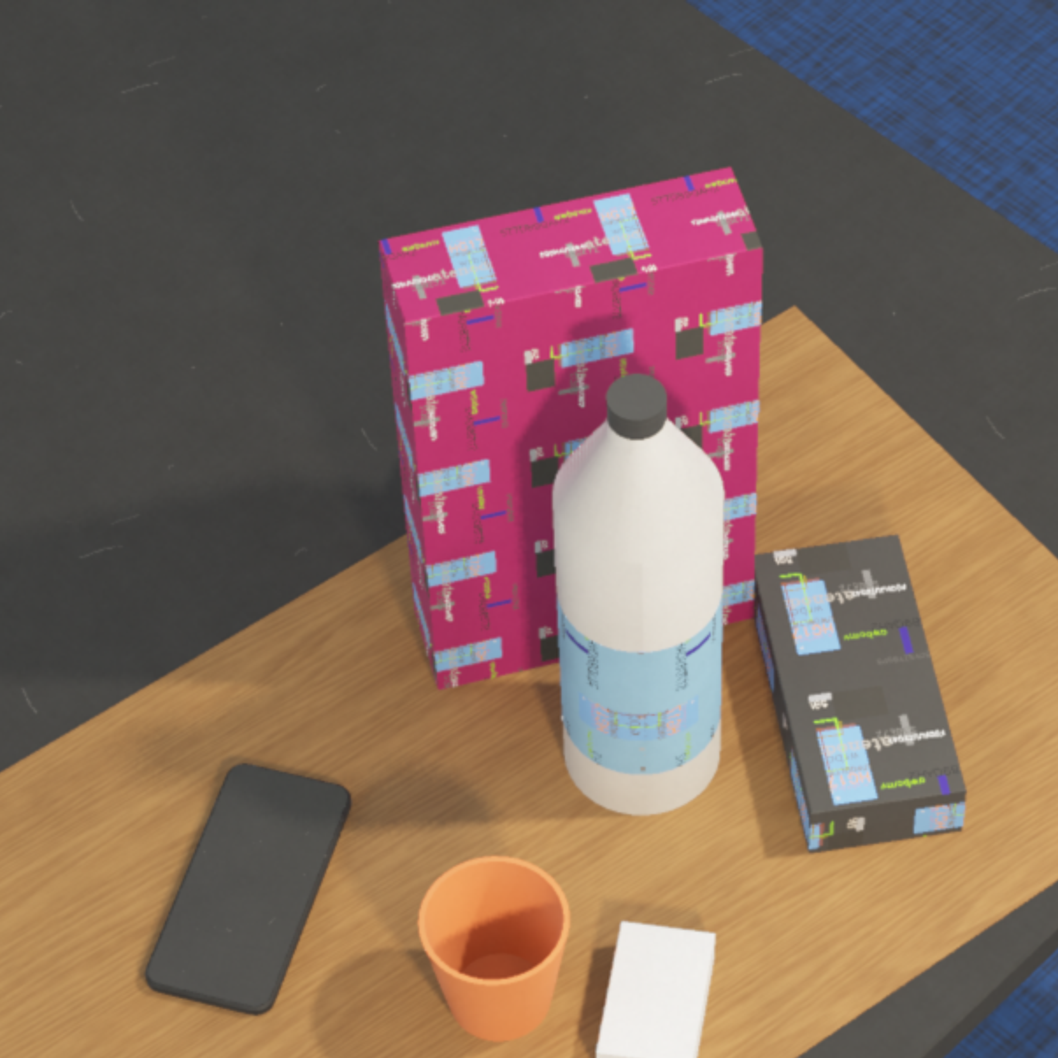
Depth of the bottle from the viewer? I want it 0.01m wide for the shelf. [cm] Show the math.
Actual span ≈ 8.6 cm
Endpoints: (557, 593), (722, 593)
Span in the image = 722 - 557 = 165 px
Focal length ≈ 3760 px
Distance from the camera = focal length × actual span / span in the image = 3760 × 8.6 / 165 = 196.0 cm
